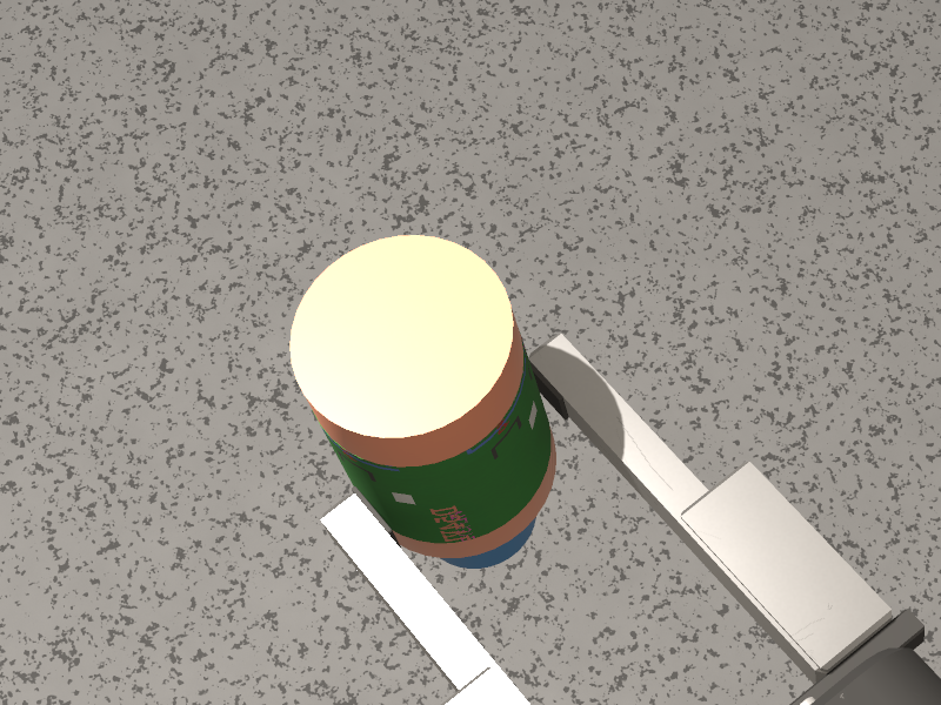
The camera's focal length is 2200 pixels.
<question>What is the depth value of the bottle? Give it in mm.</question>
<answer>roughly 454 mm</answer>
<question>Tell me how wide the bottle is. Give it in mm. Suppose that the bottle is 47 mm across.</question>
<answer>47 mm</answer>
